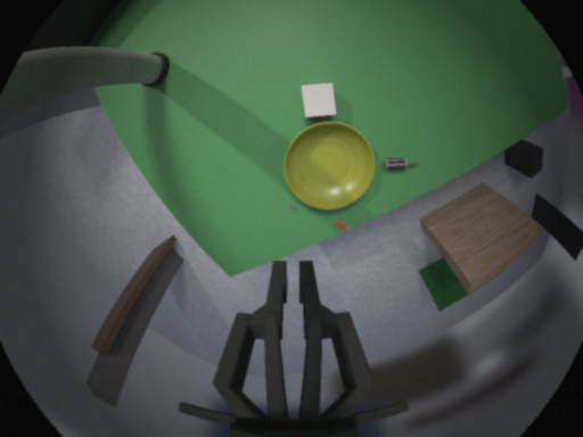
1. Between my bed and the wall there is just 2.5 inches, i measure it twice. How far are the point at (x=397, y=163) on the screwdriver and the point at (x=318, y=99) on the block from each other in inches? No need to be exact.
9
